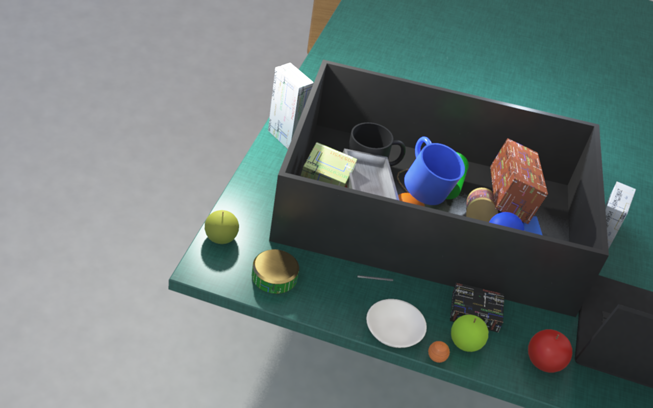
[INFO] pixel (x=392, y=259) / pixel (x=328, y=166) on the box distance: 0.7 feet
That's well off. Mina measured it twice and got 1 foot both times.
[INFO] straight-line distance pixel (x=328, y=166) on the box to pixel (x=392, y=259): 1 foot
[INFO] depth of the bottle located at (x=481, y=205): 7.5 feet
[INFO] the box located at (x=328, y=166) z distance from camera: 7.4 feet
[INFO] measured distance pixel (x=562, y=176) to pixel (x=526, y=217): 1.5 feet
